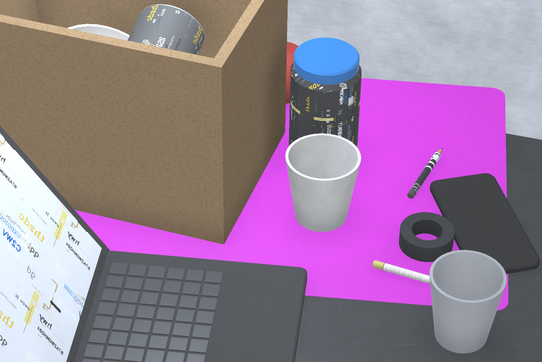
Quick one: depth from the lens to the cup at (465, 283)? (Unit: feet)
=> 4.8 feet
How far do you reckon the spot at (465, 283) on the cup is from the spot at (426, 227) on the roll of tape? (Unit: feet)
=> 0.4 feet
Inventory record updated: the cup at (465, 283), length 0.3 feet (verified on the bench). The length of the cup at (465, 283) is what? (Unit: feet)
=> 0.3 feet
